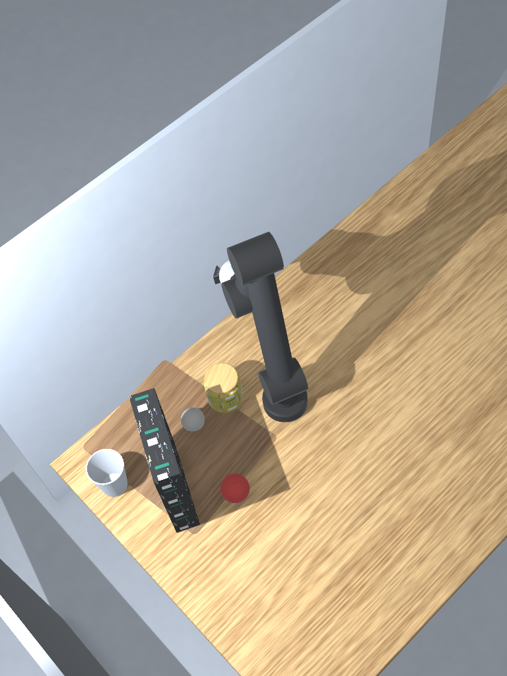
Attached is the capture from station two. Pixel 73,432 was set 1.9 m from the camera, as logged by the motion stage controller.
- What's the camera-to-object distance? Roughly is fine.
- 1.9 m
